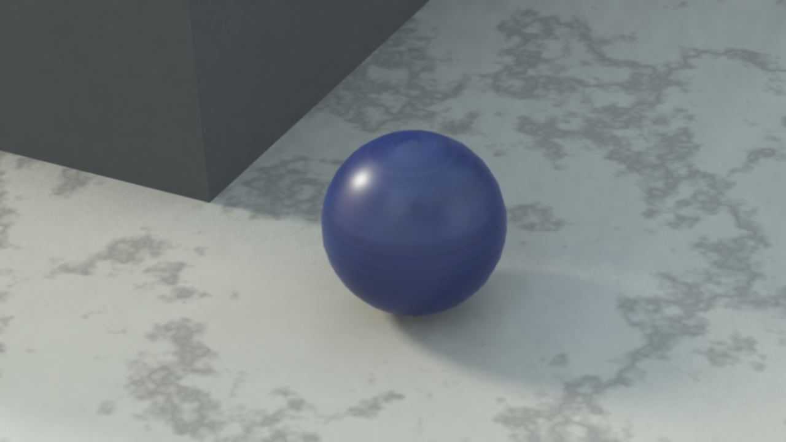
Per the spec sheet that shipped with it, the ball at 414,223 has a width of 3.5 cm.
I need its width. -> 3.5 cm.
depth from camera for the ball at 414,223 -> 35.7 cm.
